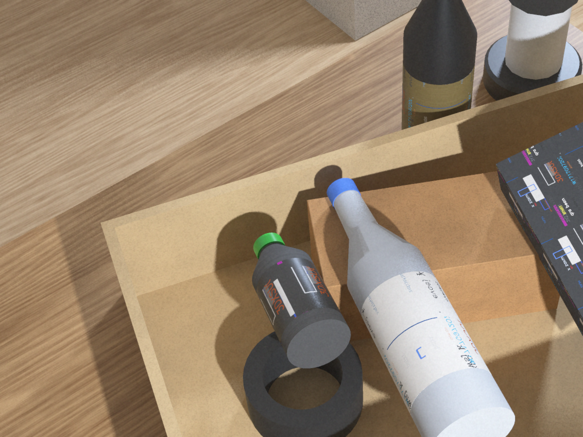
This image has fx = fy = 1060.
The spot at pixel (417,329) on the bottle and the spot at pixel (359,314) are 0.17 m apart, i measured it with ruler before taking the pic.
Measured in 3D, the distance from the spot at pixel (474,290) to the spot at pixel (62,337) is 0.475 m.
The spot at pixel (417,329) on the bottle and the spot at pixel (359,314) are 0.17 m apart.
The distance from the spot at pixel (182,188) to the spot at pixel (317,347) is 0.391 m.
